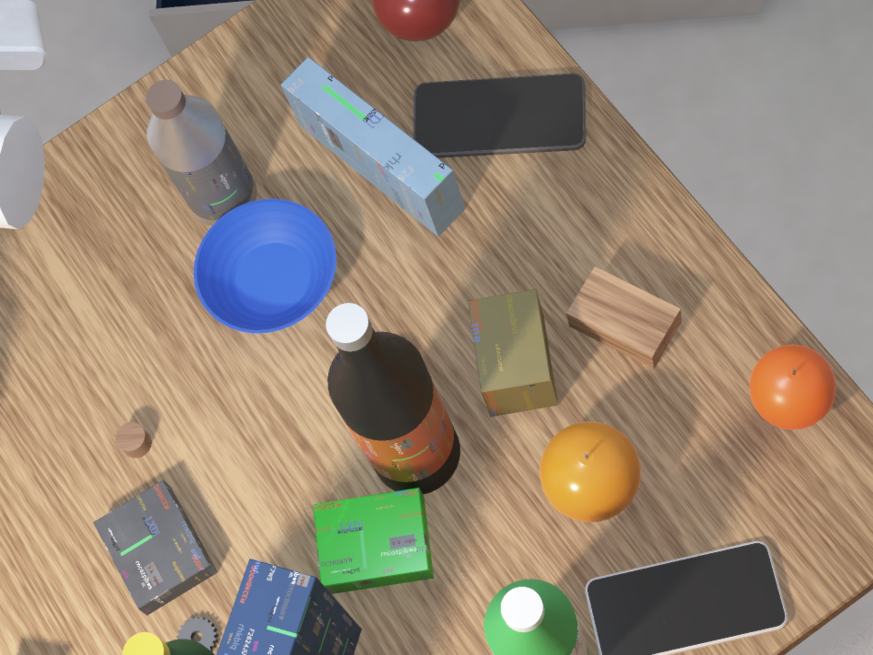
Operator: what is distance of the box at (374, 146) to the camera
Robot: 1.61 m
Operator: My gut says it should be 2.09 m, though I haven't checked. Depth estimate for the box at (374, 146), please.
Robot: 1.61 m
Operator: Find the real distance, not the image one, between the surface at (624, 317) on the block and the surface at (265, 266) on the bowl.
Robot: 0.33 m
